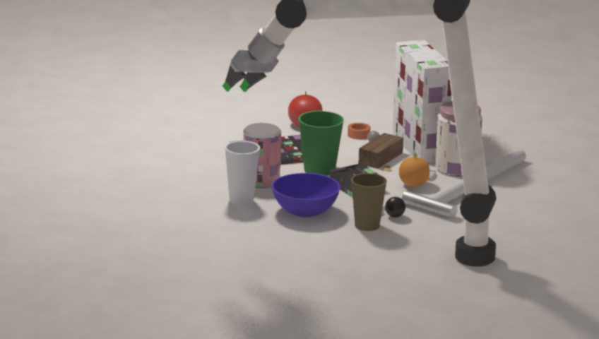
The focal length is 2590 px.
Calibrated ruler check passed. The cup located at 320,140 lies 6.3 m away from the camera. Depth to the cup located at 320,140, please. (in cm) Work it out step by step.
Distance from the camera = 630.0 cm (given)
Answer: 630.0 cm
